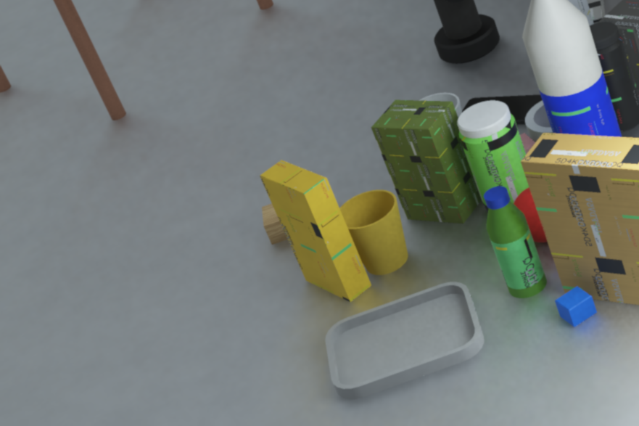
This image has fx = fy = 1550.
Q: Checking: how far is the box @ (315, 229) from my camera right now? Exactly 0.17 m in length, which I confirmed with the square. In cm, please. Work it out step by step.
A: True span = 17.0 cm (from the question)
Edges: (286, 161), (347, 300)
Span in pixels = √((347 − 286)² + (300 − 161)²) = 152 px
Depth = focal length × true span / span in pixels = 1550 × 17.0 / 152 = 173.4 cm
